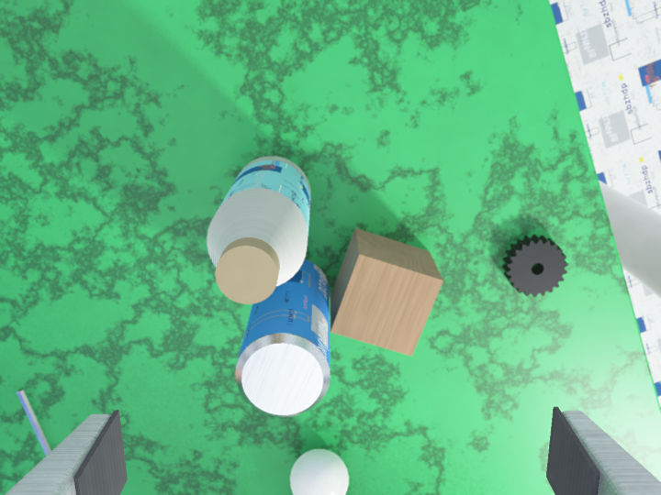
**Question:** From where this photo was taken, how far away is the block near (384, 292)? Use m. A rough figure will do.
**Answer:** 0.42

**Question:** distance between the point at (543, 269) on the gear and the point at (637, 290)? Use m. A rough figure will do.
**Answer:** 1.15

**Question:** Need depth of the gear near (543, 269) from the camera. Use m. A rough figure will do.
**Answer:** 0.47

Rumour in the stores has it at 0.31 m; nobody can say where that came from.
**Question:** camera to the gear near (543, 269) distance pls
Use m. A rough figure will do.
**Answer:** 0.47

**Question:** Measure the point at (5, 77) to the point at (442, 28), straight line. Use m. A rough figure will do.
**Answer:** 0.29

